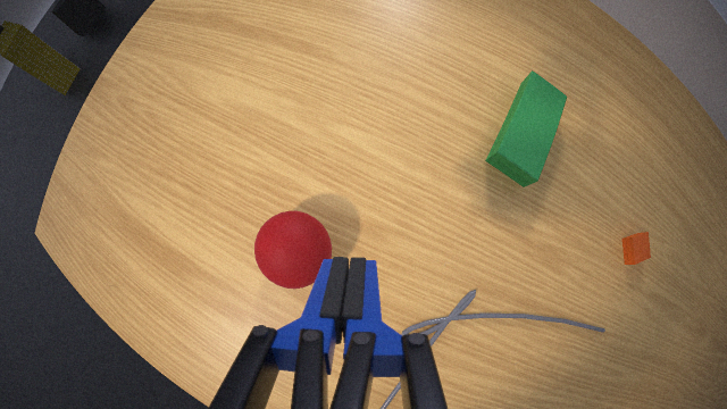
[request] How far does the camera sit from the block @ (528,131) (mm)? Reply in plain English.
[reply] The depth is 266 mm.
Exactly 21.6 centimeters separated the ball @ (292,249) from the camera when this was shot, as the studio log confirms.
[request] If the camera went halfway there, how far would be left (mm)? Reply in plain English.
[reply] That would be 108 mm.
